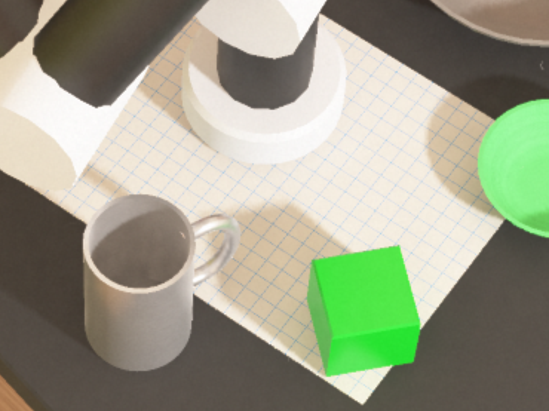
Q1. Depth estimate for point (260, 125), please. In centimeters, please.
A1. ~179 centimeters

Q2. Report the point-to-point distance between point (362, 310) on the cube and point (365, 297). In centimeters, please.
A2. ~1 centimeter

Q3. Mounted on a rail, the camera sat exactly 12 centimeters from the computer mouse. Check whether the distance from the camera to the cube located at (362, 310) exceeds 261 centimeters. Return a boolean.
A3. false

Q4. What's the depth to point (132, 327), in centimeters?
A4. ~169 centimeters

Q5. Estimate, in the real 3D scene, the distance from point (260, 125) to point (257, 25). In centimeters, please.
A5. ~12 centimeters

